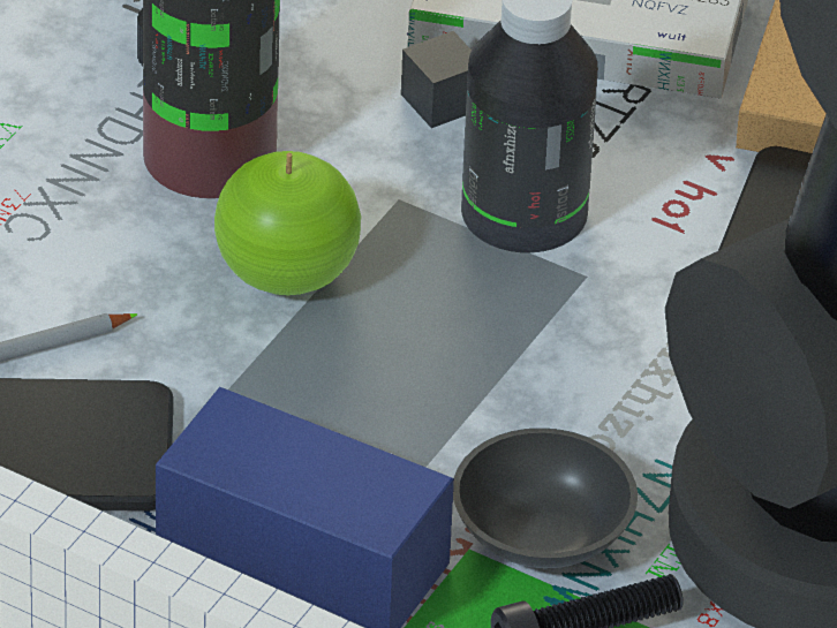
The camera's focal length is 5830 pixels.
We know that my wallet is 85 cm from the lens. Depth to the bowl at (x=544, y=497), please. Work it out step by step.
Real size: about 7.6 cm
Opposite edges: (453, 497), (636, 497)
Size in the image = 636 - 453 = 183 px
Distance = focal length * real size / size in the image = 5830 * 7.6 / 183 = 242.1 cm
